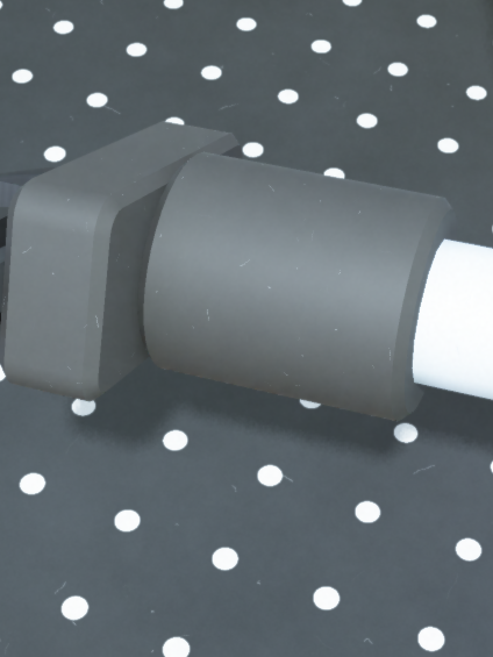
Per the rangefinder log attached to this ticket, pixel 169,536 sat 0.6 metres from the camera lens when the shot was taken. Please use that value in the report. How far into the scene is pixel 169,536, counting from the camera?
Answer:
Seen from the camera, pixel 169,536 lies at a depth of 0.6 metres.
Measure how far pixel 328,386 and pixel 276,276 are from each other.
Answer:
The distance from pixel 328,386 to pixel 276,276 is 0.035 metres.
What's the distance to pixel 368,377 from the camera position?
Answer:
The depth of pixel 368,377 is 0.415 metres.
